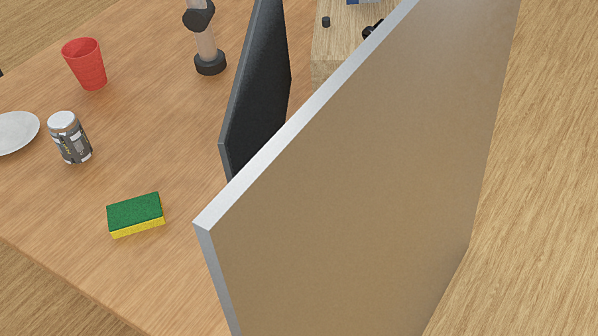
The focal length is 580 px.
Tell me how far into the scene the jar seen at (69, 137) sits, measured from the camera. I'd estimate 121.3 cm.
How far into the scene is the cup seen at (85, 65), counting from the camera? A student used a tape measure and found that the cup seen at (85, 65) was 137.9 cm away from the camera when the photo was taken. The camera is 137.9 cm from the cup seen at (85, 65).
